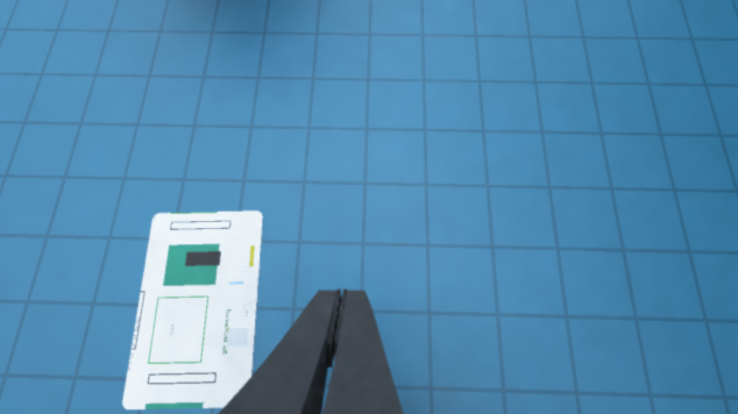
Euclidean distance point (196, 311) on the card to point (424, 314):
10.4 cm
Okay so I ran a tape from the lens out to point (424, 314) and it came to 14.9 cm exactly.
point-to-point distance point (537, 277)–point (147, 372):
17.9 cm
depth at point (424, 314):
14.9 cm
